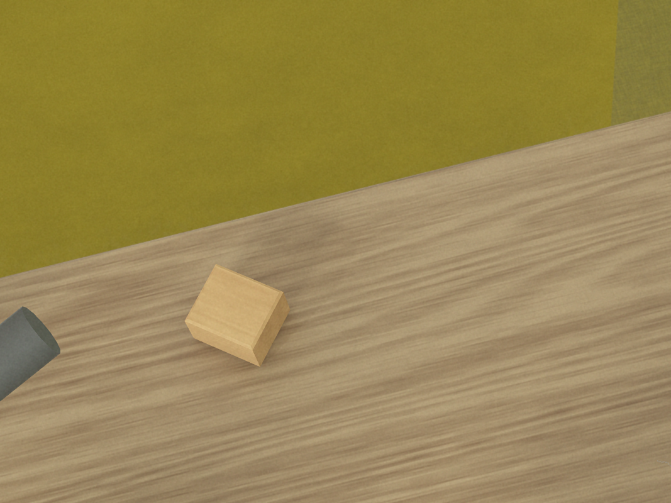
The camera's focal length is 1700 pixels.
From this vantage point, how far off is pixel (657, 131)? 695 mm
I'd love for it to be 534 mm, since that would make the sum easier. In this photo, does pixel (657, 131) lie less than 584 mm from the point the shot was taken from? no
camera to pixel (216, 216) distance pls 1418 mm
